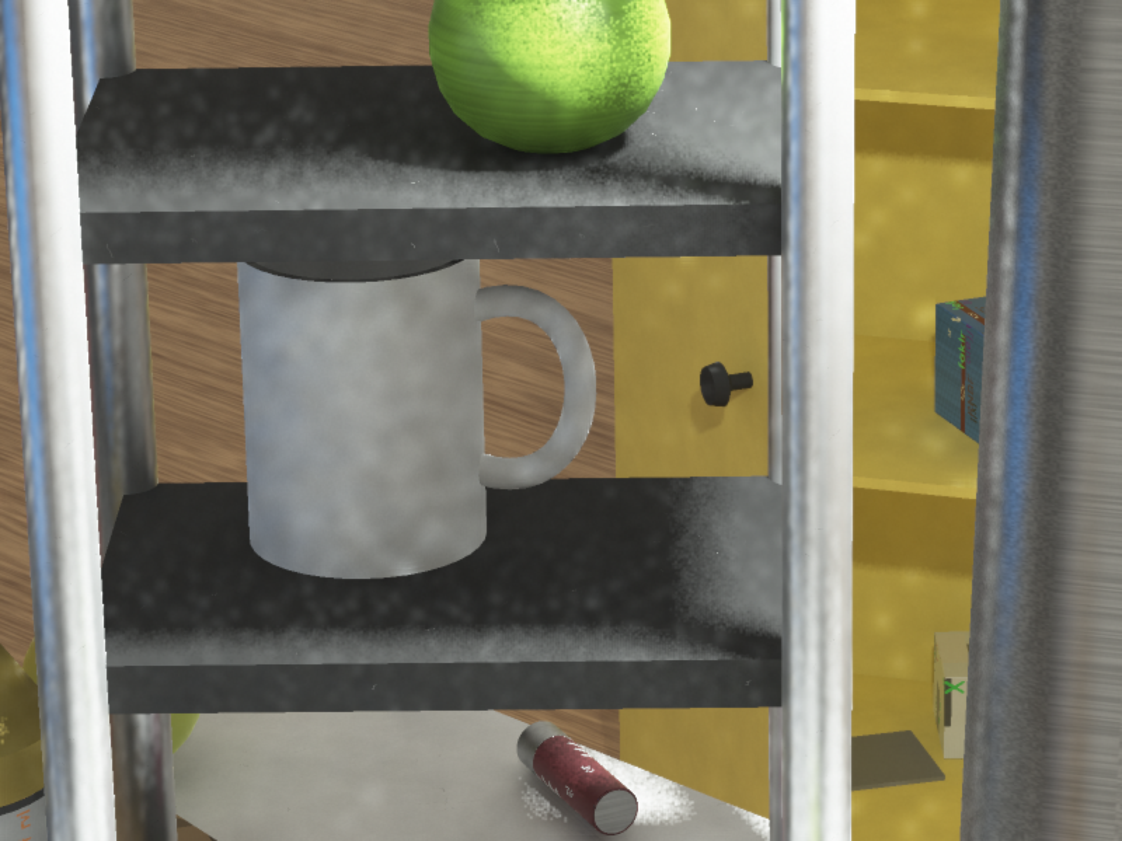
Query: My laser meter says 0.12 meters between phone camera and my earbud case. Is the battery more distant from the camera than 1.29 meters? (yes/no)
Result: Yes
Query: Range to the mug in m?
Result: 1.36 meters
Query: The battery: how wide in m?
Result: 0.02 meters
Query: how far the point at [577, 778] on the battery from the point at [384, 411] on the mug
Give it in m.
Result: 0.26 meters
